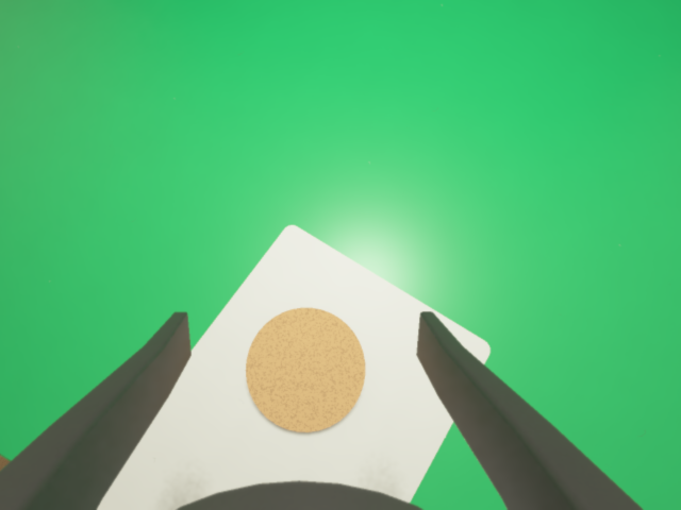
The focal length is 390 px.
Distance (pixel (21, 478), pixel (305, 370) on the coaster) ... 0.244 m
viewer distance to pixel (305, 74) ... 0.425 m
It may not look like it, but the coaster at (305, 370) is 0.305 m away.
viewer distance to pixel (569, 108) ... 0.397 m
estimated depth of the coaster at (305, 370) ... 0.305 m
